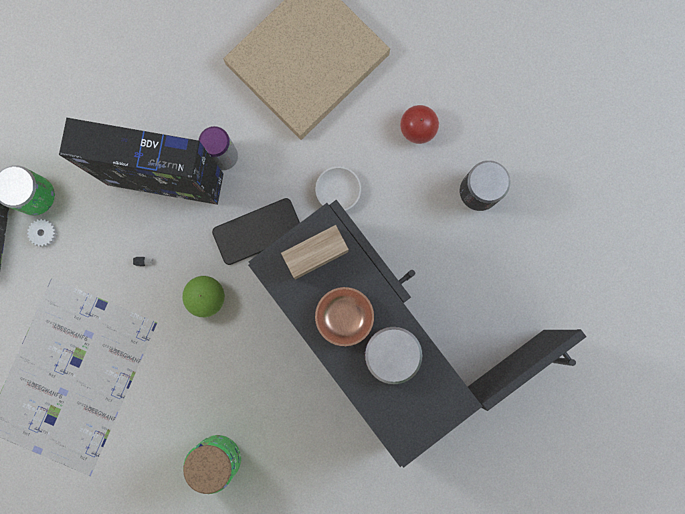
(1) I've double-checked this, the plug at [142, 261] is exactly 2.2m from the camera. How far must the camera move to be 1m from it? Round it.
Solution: 1.2m.
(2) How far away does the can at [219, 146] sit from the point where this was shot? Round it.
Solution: 2.1m.
